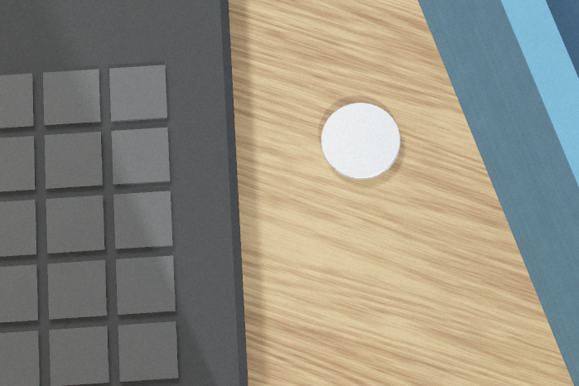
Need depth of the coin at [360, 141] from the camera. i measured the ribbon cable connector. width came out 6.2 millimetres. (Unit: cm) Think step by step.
Physical size ≈ 2.3 cm
Edge pixels: (320, 141), (399, 141)
Size in pixels = 399 - 320 = 79 px
Focal length ≈ 2430 px
Depth = focal length * physical size / size in pixels = 2430 * 2.3 / 79 = 70.7 cm
